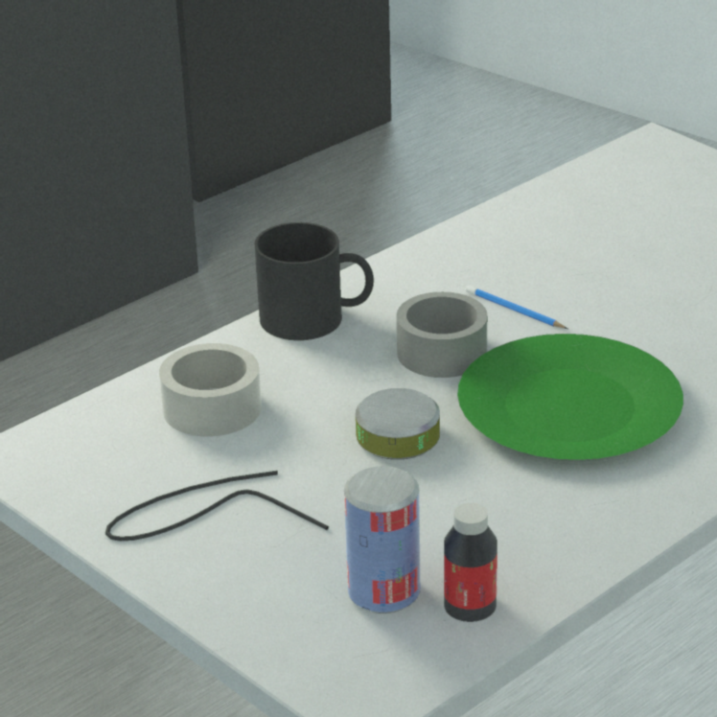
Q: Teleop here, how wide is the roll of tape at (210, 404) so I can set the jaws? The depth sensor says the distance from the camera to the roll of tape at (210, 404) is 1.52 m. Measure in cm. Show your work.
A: Depth = 152.0 cm (given)
Opposite edges: (161, 393), (259, 386)
Size in pixels = √((259 − 161)² + (393 − 386)²) = 98 px
Focal length ≈ 2010 px
Physical size = depth × size in pixels ÷ focal length = 152.0 × 98 ÷ 2010 = 7.4 cm
